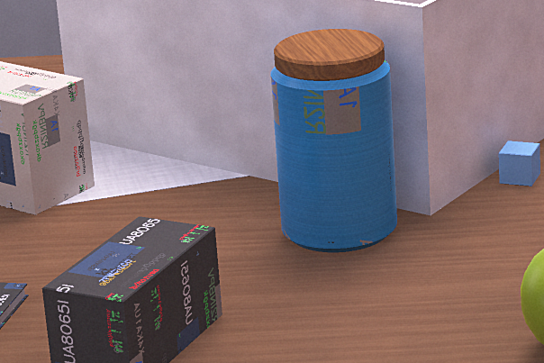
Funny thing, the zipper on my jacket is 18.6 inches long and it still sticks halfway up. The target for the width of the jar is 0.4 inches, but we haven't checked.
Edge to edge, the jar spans 3.4 inches.
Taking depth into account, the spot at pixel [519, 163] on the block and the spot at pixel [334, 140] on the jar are 7.8 inches apart.
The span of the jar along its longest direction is 6.5 inches.
